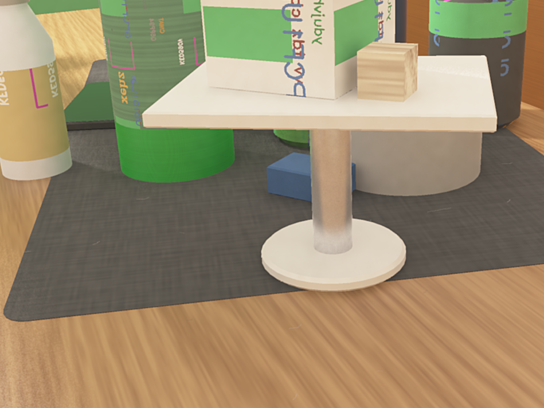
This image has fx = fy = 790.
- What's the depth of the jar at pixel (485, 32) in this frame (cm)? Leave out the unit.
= 60.4
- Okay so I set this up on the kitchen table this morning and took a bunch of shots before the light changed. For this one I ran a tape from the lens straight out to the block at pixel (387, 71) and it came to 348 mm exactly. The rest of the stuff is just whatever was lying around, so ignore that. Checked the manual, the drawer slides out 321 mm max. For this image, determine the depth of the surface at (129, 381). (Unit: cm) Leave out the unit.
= 33.5
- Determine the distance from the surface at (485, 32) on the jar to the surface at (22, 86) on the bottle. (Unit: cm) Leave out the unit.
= 33.5
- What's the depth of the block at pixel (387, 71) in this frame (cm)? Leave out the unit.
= 34.8
